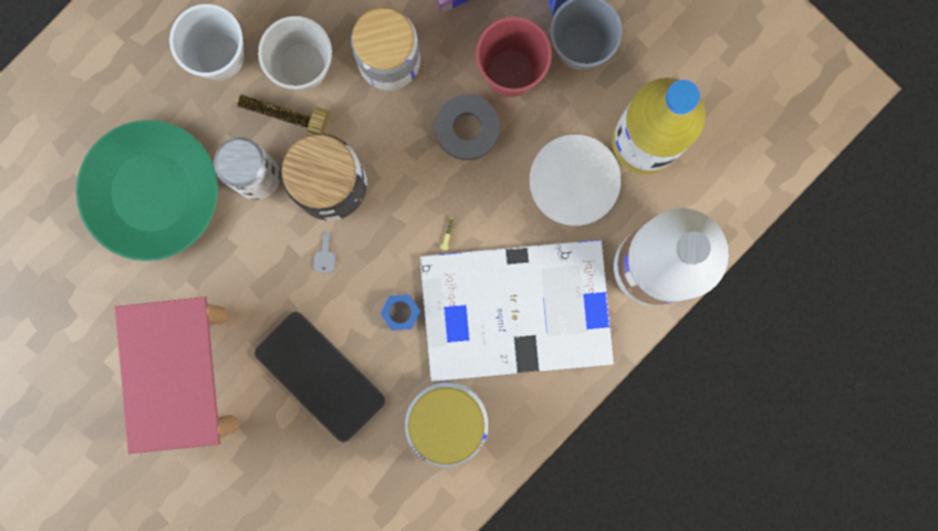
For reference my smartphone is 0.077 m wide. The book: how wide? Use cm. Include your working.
Depth ≈ 166.7 cm
Opposite edges: (510, 248), (522, 372)
Size in pixels = √((522 − 510)² + (372 − 248)²) = 125 px
Focal length ≈ 1500 px
Physical size = depth × size in pixels ÷ focal length = 166.7 × 125 ÷ 1500 = 13.9 cm
